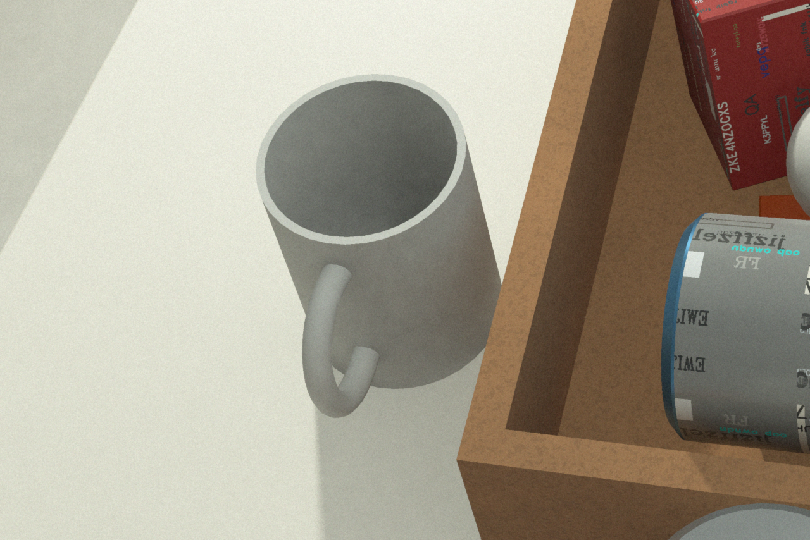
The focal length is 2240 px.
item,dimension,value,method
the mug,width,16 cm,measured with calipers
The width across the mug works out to 16 cm.
